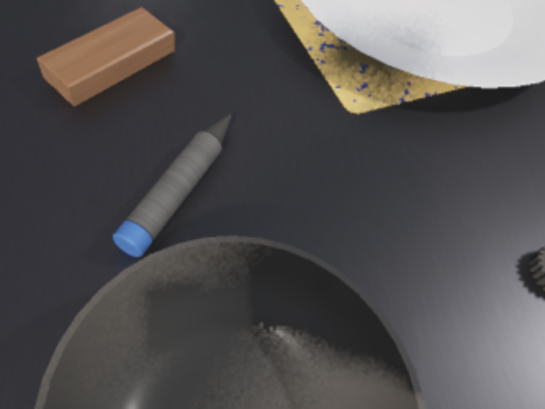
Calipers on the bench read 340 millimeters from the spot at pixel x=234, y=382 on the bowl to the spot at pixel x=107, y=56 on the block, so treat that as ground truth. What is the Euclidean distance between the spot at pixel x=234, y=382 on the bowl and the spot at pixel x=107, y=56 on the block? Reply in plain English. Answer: The vector from the spot at pixel x=234, y=382 on the bowl to the spot at pixel x=107, y=56 on the block has a length of 340 millimeters.
